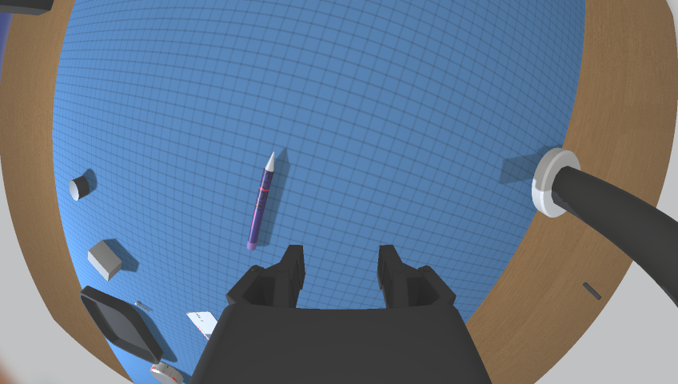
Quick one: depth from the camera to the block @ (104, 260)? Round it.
25 cm
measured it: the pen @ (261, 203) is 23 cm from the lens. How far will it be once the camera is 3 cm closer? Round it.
20 cm
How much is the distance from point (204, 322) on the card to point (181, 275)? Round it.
9 cm
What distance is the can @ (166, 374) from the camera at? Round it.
35 cm
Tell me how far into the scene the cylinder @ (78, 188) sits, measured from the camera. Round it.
21 cm
